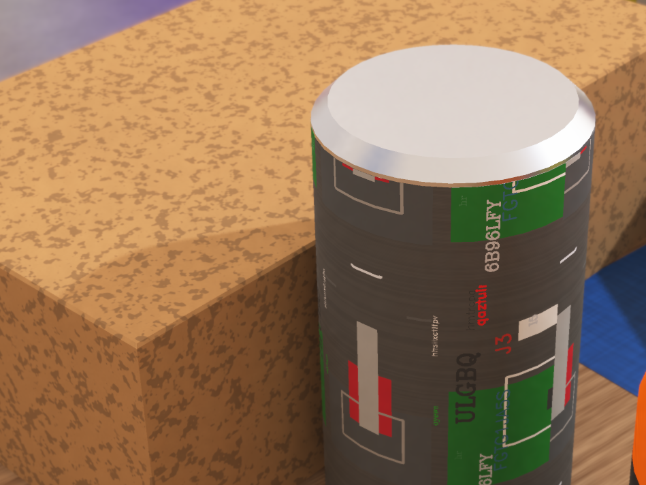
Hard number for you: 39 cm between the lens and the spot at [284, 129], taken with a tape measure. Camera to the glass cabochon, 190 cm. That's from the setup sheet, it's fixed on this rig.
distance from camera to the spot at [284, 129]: 39 cm.
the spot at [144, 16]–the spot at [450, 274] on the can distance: 180 cm.
